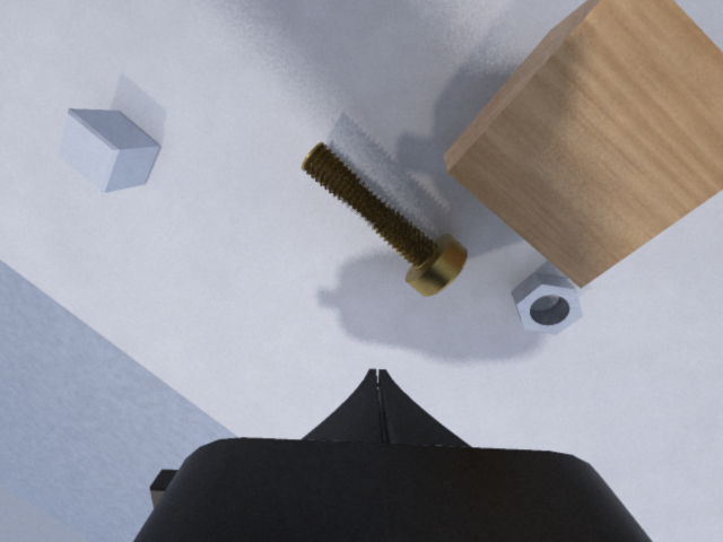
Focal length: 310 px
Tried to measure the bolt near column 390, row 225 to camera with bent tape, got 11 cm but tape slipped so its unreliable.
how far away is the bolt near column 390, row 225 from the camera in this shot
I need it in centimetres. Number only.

14

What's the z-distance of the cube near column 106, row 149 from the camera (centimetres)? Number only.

15

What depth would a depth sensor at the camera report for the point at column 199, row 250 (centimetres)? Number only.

19

